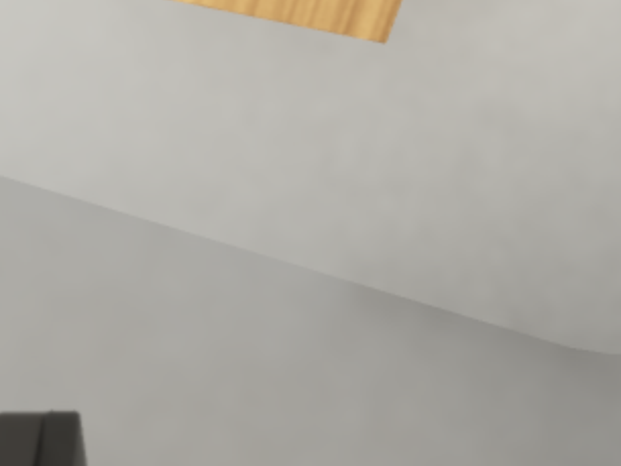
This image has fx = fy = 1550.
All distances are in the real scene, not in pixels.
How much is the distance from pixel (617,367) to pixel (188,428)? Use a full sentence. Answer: The Euclidean distance from pixel (617,367) to pixel (188,428) measures 8.9 centimeters.
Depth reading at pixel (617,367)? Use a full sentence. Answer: Seen from the camera, pixel (617,367) lies at a depth of 27.2 centimeters.
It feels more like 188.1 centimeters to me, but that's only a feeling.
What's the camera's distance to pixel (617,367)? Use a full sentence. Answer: Along the camera's viewing axis, pixel (617,367) is 27.2 centimeters out.
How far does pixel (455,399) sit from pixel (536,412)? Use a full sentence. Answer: A straight line from pixel (536,412) to pixel (455,399) would be 1.6 centimeters long.
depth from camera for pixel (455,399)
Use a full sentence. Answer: Relative to the camera, pixel (455,399) sits at a depth of 24.8 centimeters.
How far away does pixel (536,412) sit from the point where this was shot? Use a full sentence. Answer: The depth of pixel (536,412) is 25.5 centimeters.
